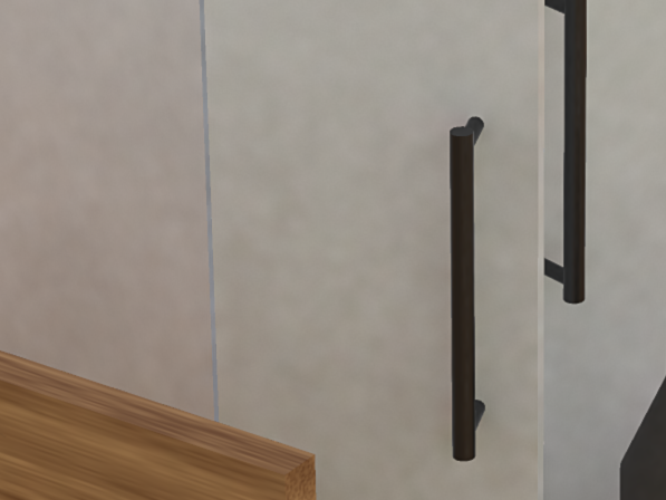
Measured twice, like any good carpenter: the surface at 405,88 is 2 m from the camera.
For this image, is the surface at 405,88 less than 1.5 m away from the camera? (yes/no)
no
